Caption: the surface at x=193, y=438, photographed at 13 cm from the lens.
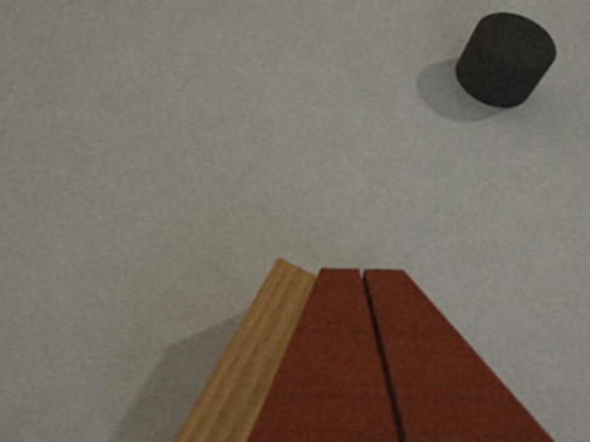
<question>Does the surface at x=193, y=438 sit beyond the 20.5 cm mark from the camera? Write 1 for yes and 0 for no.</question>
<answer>0</answer>
